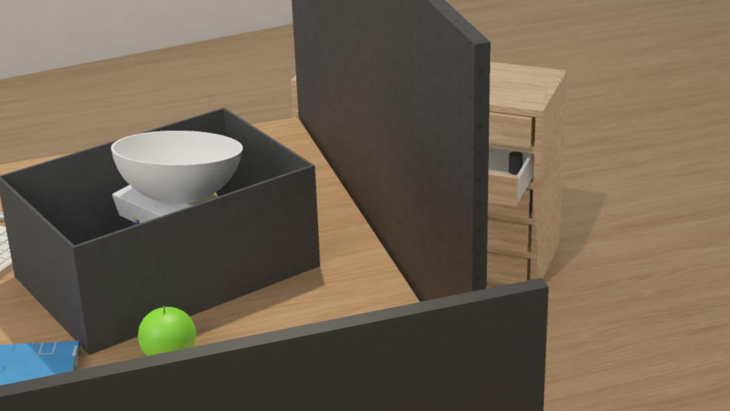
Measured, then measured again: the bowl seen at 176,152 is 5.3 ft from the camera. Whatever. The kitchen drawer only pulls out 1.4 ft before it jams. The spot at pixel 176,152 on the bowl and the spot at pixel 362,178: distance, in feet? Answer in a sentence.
I get 0.8 ft.

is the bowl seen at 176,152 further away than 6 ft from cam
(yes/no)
No.

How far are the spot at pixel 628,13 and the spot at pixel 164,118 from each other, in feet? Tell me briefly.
4.9 ft

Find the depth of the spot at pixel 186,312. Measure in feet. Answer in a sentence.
The camera is 5 ft from the spot at pixel 186,312.

